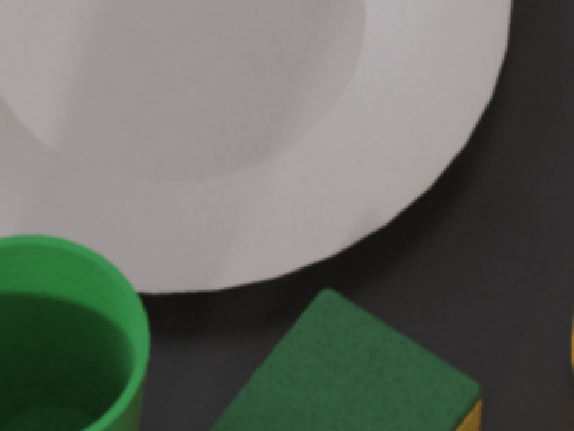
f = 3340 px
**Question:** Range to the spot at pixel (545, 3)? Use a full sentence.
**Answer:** The distance from the camera to the spot at pixel (545, 3) is 114.6 cm.

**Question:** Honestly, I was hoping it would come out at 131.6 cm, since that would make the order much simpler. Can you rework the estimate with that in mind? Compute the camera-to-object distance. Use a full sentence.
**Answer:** The z-distance from the camera to the spot at pixel (545, 3) is 114.6 cm.

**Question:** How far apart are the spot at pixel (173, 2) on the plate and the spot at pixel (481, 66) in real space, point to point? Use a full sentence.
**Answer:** The vector from the spot at pixel (173, 2) on the plate to the spot at pixel (481, 66) has a length of 11.1 cm.

